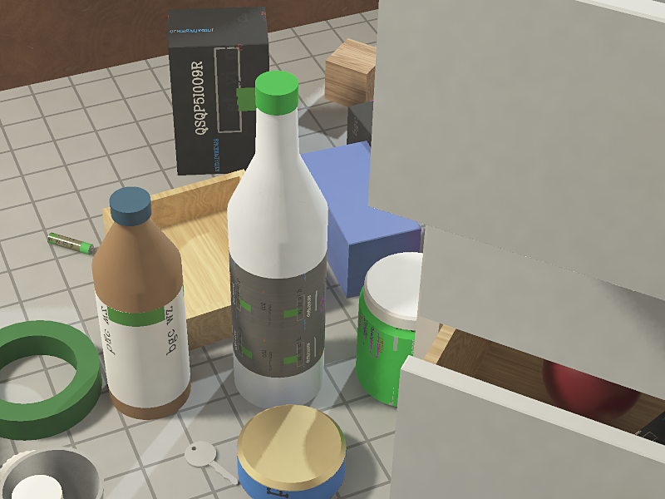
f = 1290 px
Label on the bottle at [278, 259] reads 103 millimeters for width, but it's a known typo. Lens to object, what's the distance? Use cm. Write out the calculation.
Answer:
Actual span ~ 7.4 cm
Edge pixels: (229, 239), (327, 239)
Span in pixels = 327 - 229 = 98 px
Depth = focal length * actual span / span in pixels = 1290 * 7.4 / 98 = 97.4 cm
